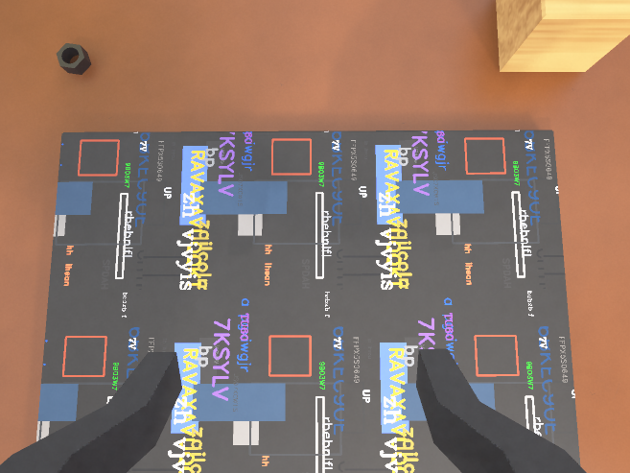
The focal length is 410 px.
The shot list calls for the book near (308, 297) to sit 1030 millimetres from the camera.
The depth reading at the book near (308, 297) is 190 millimetres.
